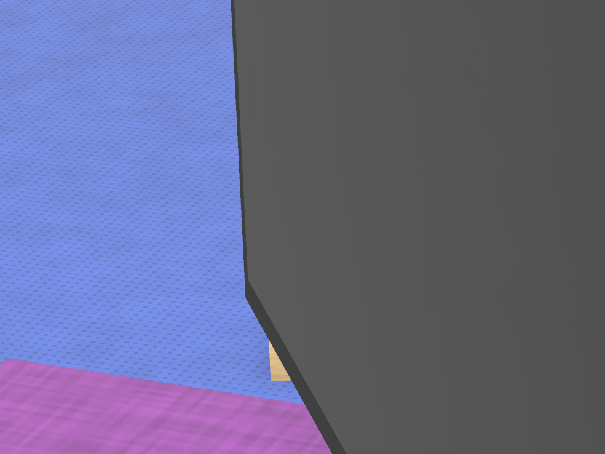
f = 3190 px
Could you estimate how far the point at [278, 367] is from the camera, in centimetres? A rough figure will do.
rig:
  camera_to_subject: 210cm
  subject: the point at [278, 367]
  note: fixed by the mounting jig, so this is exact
210cm
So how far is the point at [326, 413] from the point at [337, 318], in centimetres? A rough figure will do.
3cm
